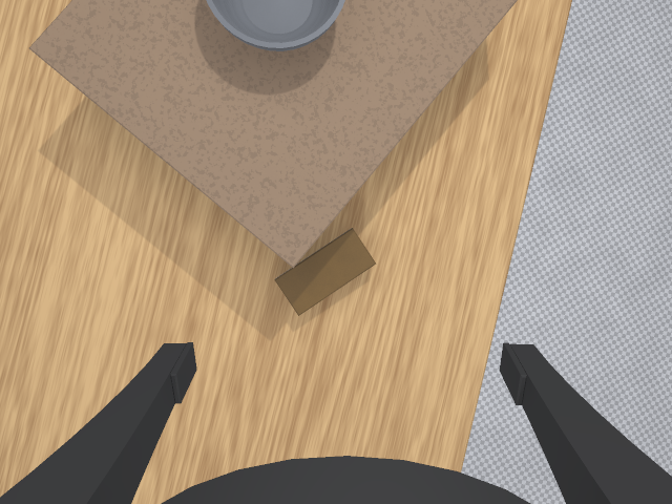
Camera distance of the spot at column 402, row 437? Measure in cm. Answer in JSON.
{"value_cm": 39.6}
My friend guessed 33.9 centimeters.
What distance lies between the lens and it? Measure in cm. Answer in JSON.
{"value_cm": 39.6}
